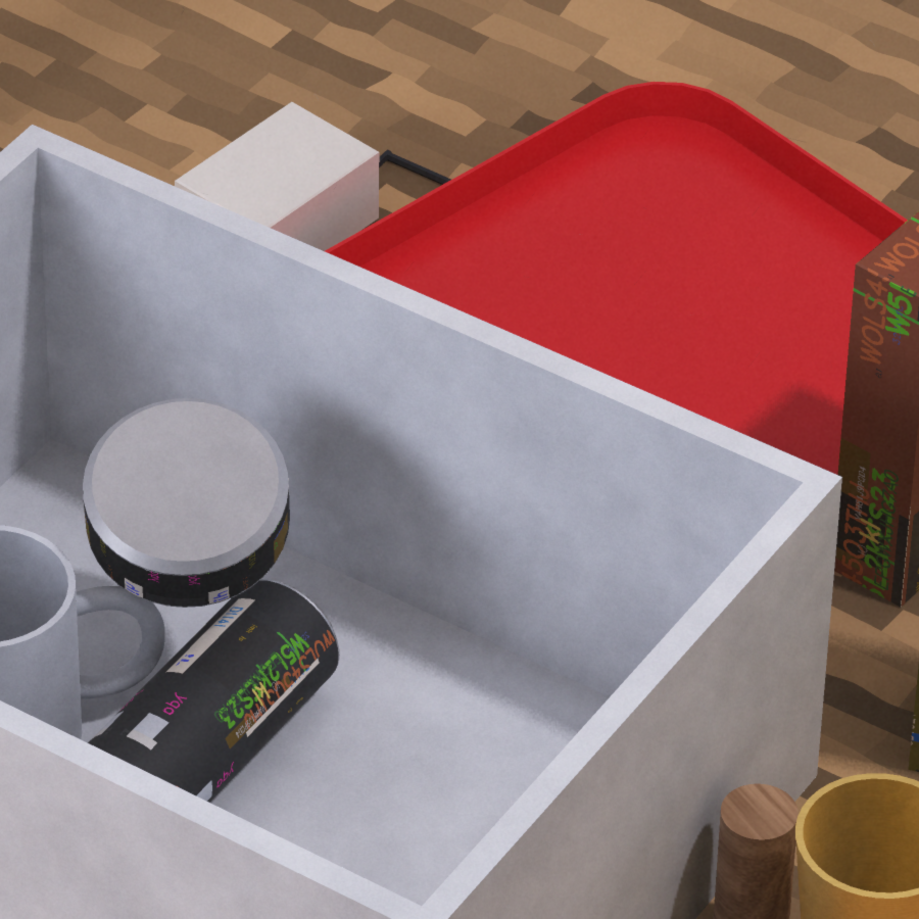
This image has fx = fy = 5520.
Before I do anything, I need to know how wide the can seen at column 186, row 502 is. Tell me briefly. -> Maybe 0.3 ft.
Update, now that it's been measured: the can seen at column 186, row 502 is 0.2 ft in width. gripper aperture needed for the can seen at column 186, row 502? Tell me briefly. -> 0.2 ft
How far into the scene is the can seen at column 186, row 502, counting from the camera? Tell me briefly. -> It's 5.4 ft away.
